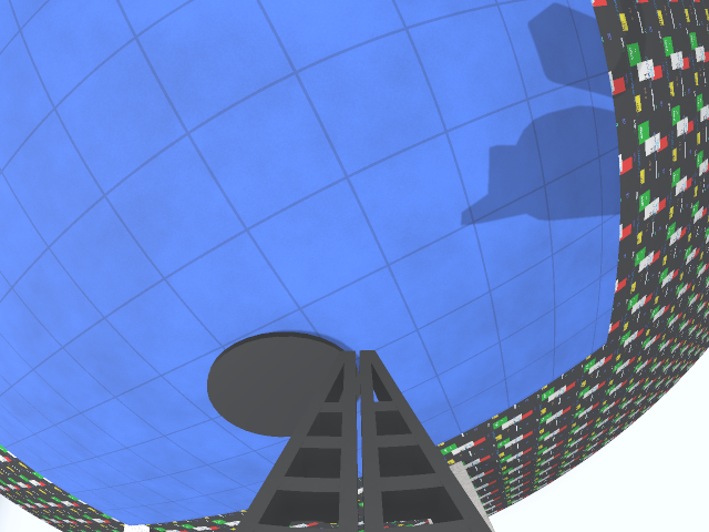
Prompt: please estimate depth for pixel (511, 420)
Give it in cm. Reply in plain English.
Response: Close to 179.3cm.

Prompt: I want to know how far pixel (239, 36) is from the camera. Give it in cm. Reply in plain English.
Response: Depth: 10.3cm.

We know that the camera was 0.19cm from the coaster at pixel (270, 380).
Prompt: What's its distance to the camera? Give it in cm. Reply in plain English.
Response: That 0.19cm doesn't fit this picture. I'd estimate 18.3cm.

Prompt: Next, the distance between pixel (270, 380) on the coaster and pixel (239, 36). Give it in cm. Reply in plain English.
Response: Around 17.4cm.

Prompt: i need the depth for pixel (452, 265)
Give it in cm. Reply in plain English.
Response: 17.4cm from the camera.

